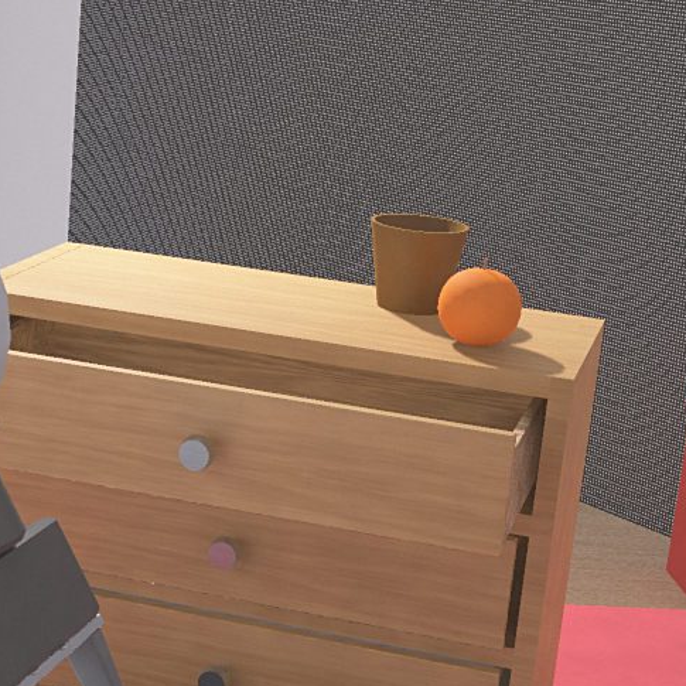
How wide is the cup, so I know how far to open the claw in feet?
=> 0.2 feet
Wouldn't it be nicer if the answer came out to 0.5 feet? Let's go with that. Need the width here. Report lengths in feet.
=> 0.2 feet
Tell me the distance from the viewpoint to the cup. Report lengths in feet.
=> 5.1 feet
